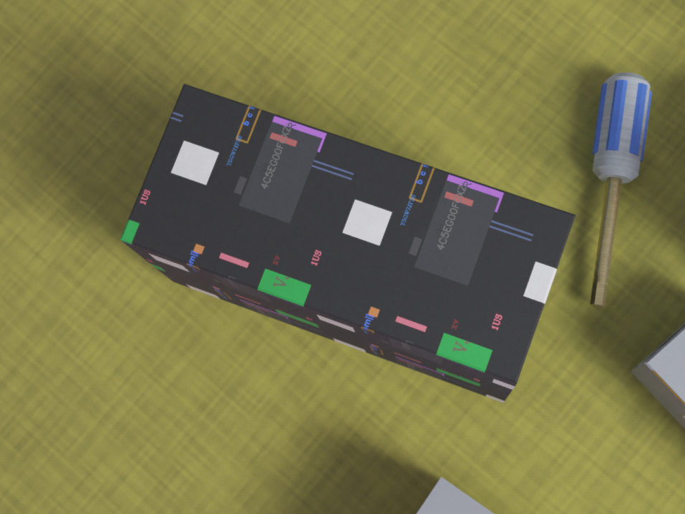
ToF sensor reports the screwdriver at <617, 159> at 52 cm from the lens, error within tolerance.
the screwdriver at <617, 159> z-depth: 52 cm
